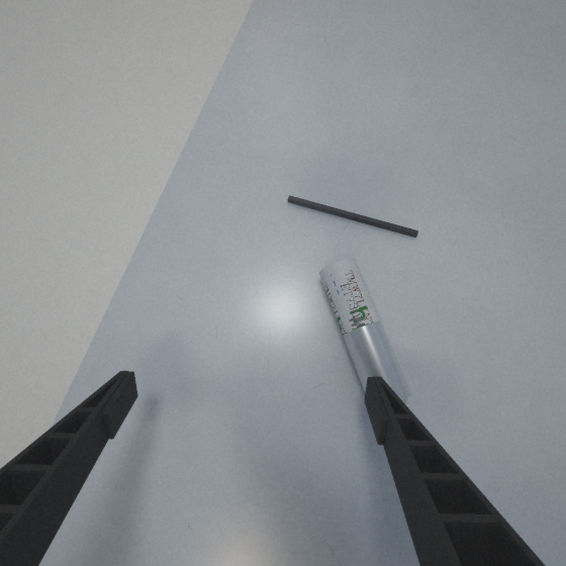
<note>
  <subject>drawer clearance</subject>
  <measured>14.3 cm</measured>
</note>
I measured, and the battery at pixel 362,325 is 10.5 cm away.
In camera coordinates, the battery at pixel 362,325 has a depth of 10.5 cm.
